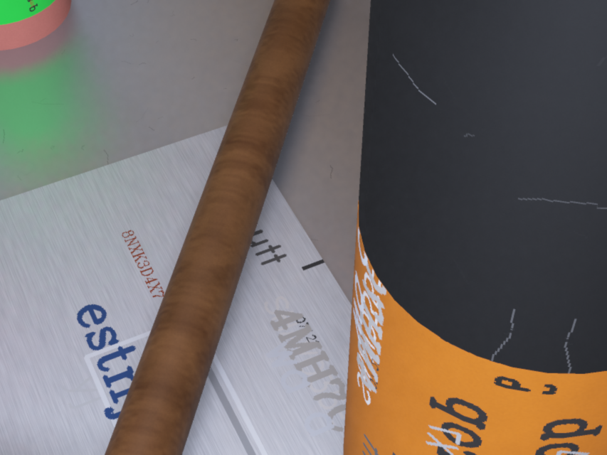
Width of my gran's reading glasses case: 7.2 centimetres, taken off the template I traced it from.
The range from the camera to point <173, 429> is 39.7 centimetres.
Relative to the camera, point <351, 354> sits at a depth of 31.7 centimetres.
